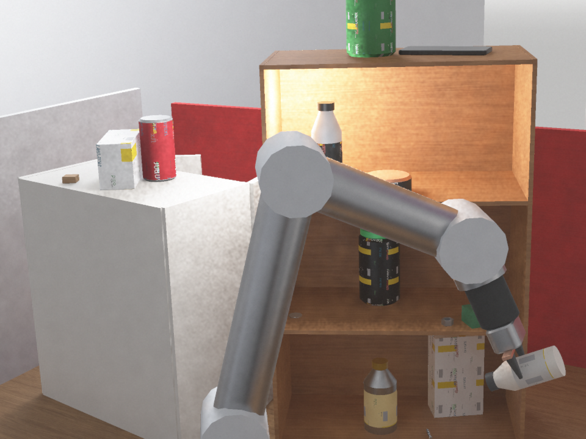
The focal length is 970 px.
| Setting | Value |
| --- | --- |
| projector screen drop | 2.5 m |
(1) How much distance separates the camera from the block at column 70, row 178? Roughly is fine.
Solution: 1.9 m
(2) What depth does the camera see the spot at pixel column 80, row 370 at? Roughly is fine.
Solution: 2 m
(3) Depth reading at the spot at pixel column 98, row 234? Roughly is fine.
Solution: 1.8 m
